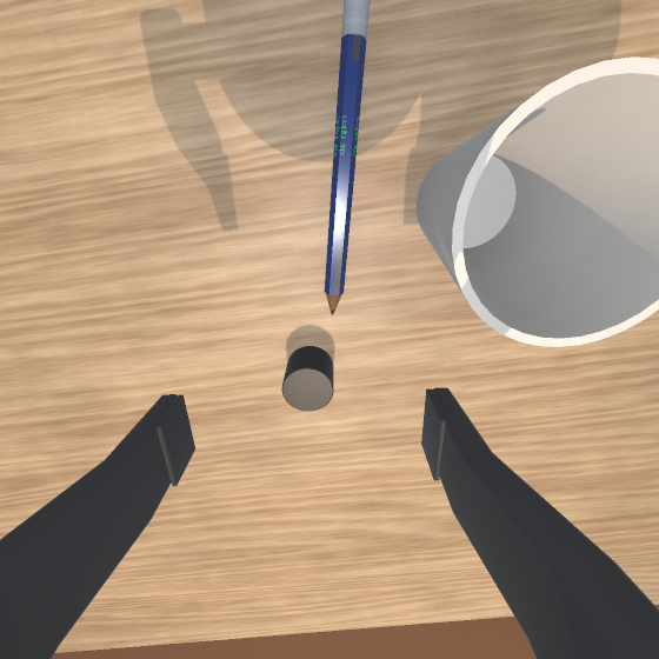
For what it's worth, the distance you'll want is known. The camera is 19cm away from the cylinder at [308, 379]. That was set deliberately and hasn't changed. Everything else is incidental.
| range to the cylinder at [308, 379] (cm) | 19 |
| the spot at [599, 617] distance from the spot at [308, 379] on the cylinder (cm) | 15 |
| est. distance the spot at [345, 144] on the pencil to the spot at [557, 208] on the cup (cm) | 9.6 |
